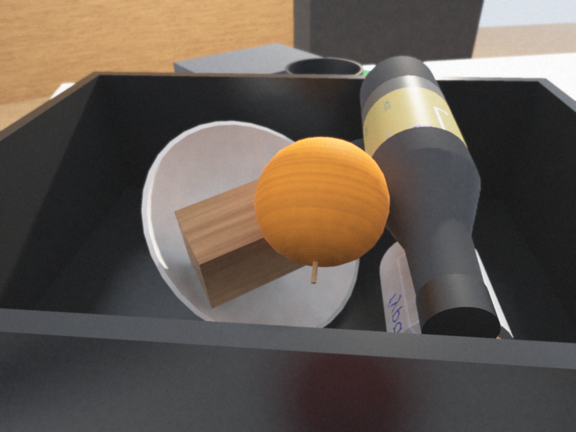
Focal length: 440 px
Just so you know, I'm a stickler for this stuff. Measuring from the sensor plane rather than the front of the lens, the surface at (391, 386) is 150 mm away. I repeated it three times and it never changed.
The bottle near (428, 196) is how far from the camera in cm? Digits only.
21.7

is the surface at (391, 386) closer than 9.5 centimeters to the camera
nope

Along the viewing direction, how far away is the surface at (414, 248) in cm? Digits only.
20.6

